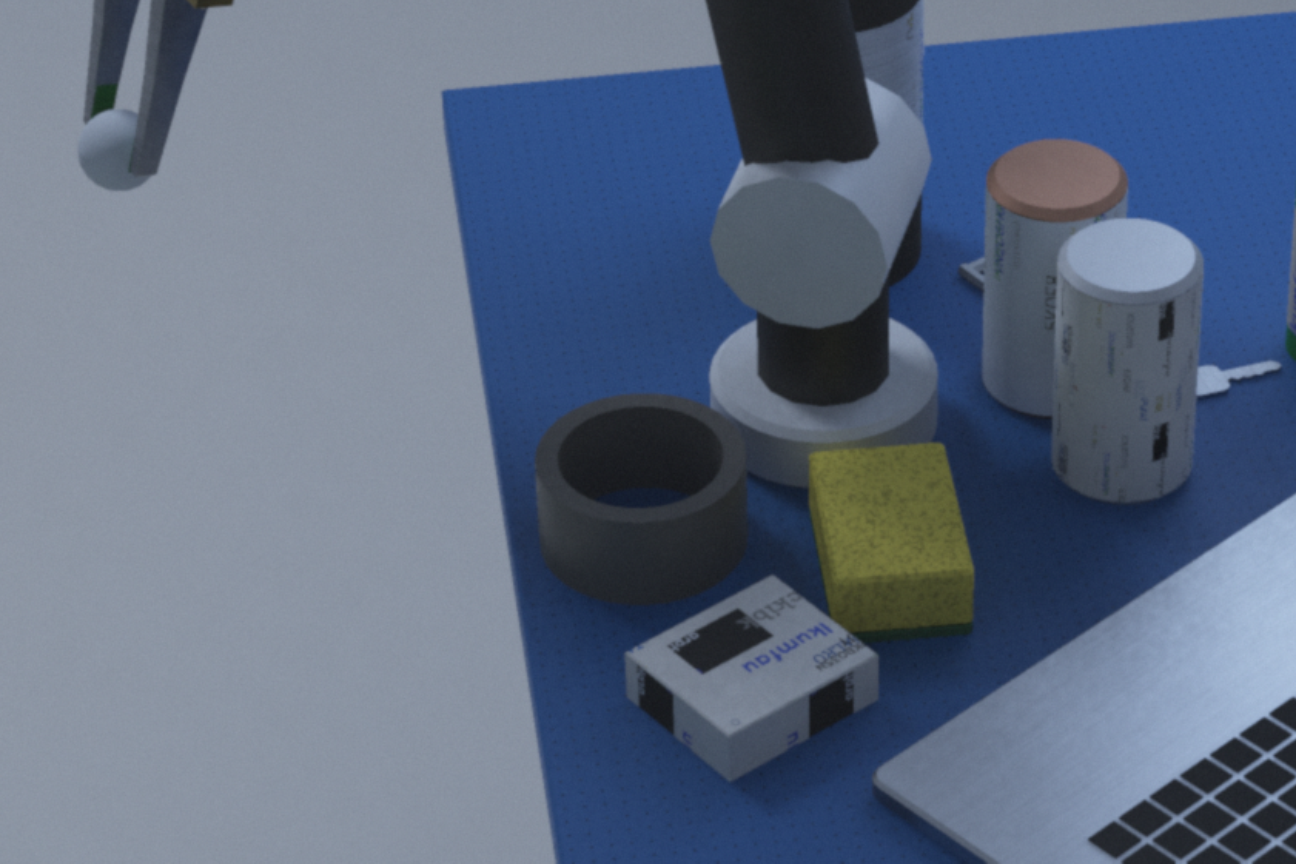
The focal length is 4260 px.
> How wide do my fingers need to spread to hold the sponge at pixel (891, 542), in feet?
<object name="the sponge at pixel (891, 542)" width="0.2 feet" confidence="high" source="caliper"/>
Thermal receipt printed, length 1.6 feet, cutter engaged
0.2
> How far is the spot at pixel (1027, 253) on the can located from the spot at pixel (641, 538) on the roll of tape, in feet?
0.7
